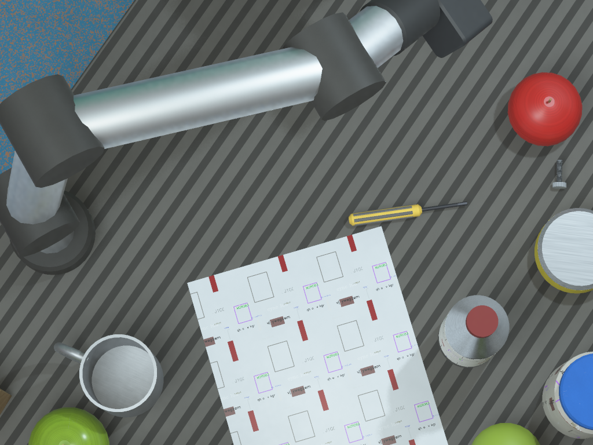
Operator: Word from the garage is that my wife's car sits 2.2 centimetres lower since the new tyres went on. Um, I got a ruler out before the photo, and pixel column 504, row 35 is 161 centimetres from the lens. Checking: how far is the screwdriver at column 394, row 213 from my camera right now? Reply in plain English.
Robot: 158 centimetres.
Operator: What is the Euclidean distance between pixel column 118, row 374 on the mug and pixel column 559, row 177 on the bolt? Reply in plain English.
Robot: 40 centimetres
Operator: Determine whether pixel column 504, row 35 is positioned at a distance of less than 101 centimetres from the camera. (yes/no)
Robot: No.
